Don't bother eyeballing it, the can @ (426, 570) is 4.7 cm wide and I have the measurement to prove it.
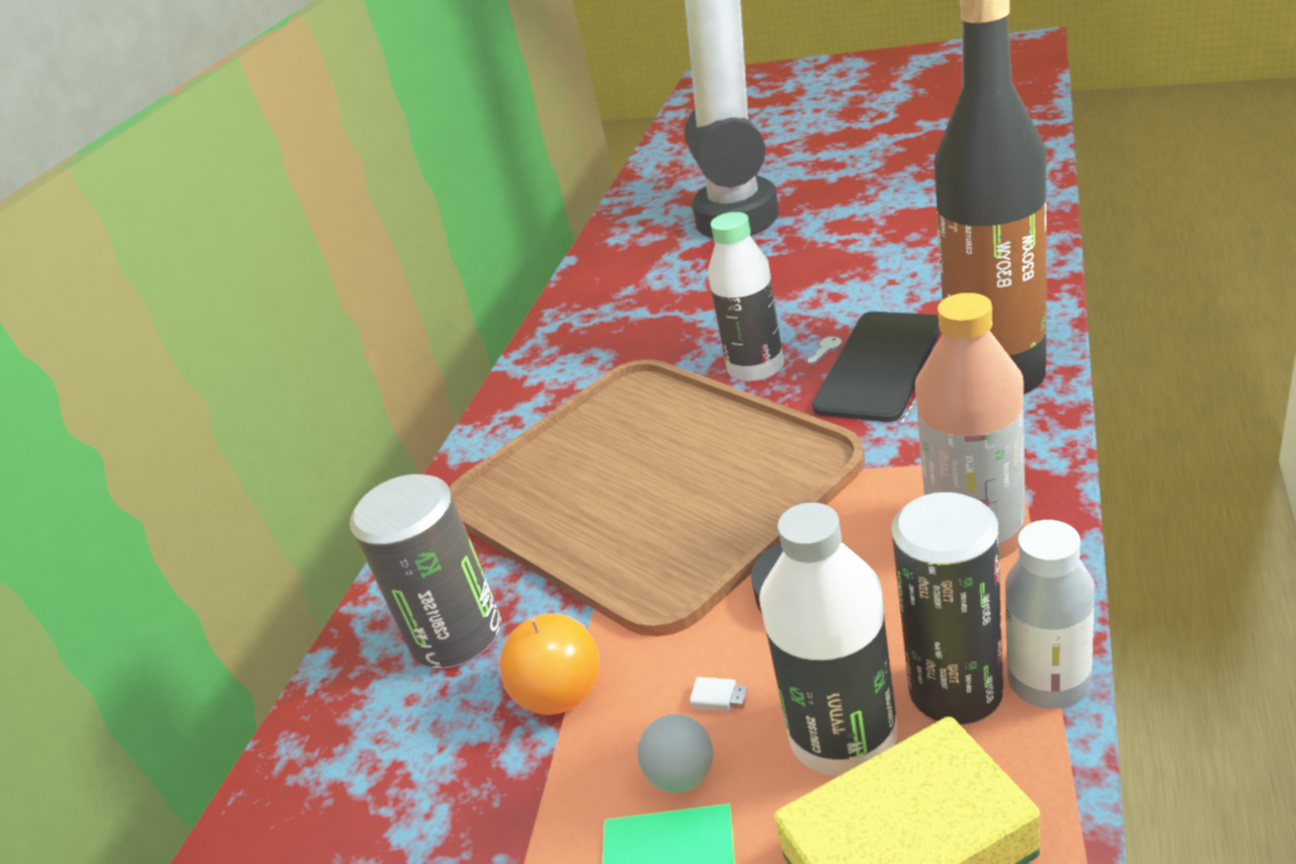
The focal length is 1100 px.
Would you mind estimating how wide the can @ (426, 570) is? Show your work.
Physical size ≈ 4.7 cm, as given
Answer: 4.7 cm
